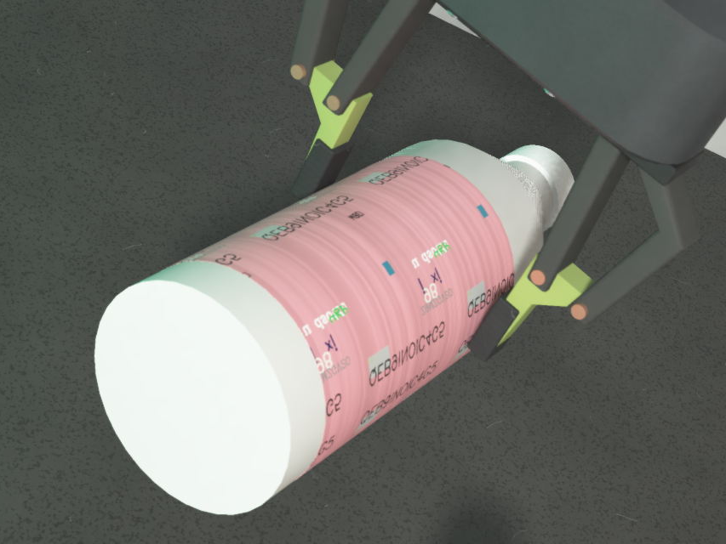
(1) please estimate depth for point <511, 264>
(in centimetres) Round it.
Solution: The camera sees point <511, 264> at a depth of 45 cm.
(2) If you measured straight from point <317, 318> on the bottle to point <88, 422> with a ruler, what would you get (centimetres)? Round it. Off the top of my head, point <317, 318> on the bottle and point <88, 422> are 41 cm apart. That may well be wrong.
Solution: Straight-line distance, point <317, 318> on the bottle to point <88, 422>: 19 cm.
